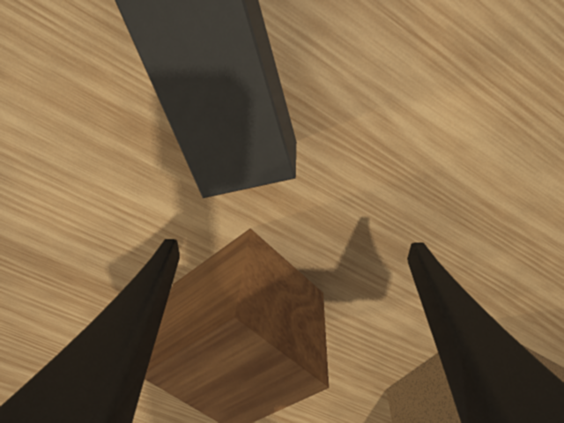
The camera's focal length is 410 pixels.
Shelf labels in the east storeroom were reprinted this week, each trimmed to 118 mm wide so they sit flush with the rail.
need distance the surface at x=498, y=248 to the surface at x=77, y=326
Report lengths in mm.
249 mm
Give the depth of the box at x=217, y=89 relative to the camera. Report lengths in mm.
132 mm
